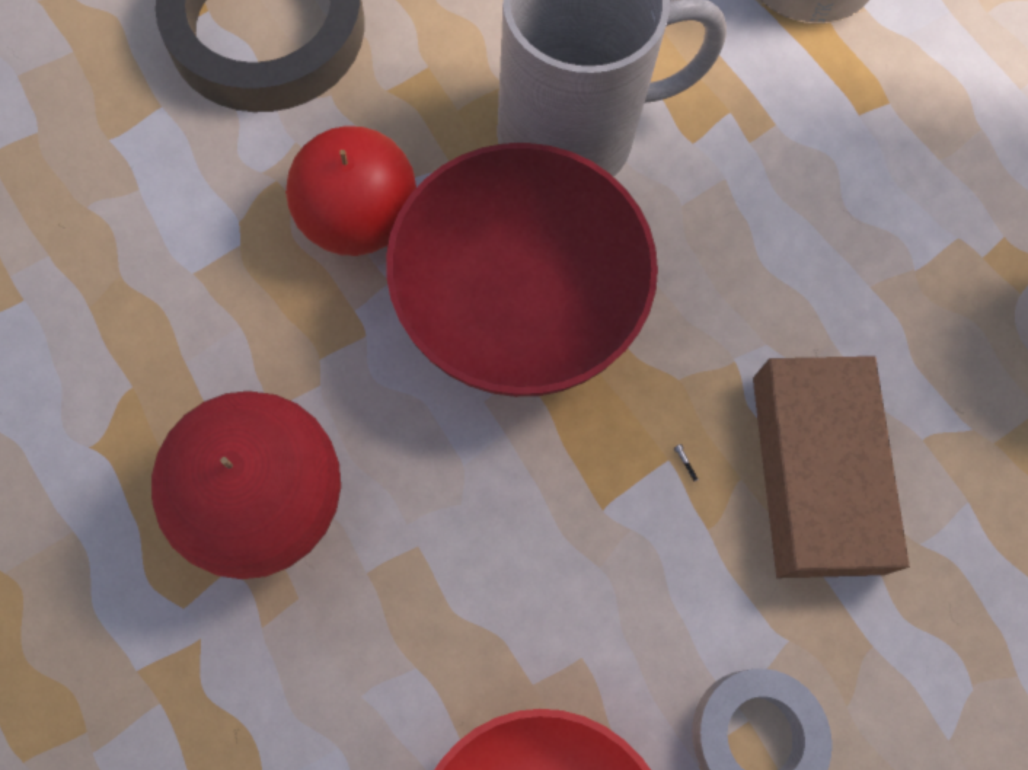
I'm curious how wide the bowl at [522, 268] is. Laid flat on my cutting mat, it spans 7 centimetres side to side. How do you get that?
Real size ≈ 7.0 cm, as given
No estimate is needed, so the answer is 7.0 cm.
